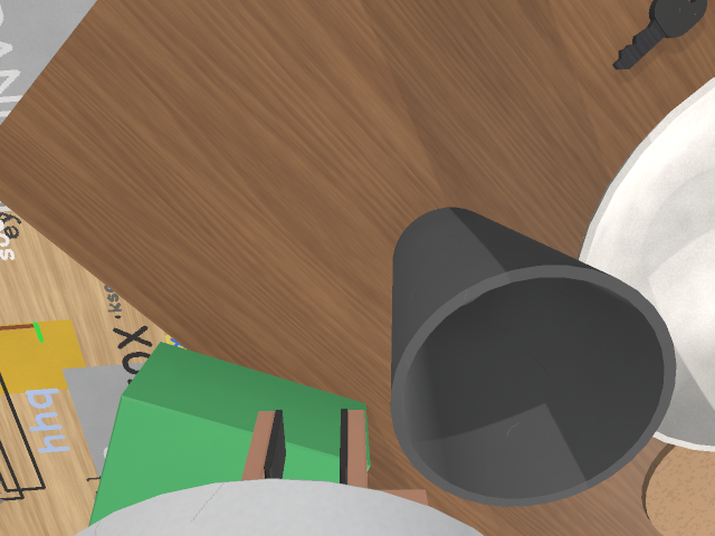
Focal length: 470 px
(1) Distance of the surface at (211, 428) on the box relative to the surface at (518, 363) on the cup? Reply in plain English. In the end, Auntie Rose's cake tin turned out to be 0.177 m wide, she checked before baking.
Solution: Approximately 0.125 m.
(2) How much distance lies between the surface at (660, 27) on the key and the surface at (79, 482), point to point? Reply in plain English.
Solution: The distance is about 0.351 m.
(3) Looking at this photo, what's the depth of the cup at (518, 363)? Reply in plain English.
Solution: Estimated at 0.176 m.
